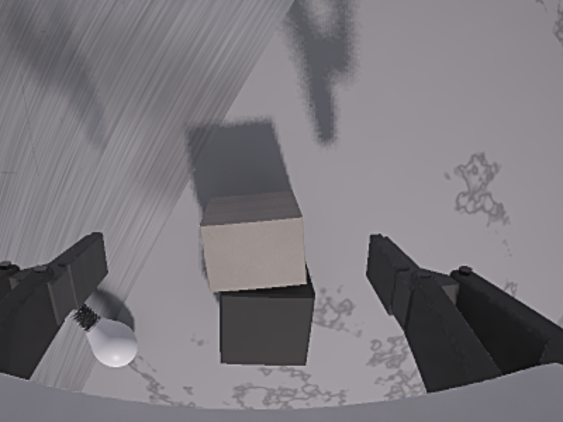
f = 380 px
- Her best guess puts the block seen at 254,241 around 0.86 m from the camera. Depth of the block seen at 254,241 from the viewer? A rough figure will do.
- 0.15 m.
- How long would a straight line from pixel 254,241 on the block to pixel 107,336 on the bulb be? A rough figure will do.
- 0.11 m.
